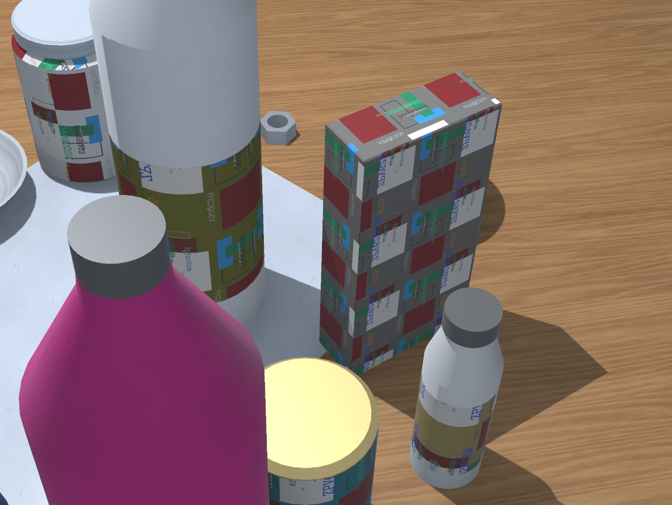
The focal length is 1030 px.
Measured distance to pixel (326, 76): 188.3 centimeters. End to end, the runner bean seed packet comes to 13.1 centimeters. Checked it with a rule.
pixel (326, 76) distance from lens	188.3 centimeters.
